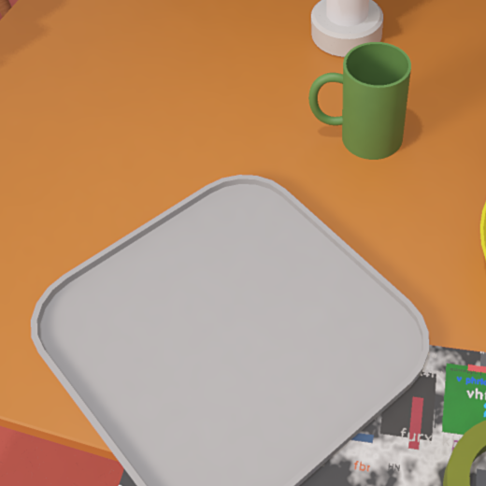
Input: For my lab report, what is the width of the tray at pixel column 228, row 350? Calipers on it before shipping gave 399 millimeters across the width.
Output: 399 millimeters
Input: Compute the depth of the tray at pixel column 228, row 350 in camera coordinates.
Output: 900 millimeters
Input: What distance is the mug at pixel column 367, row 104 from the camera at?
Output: 1004 millimeters
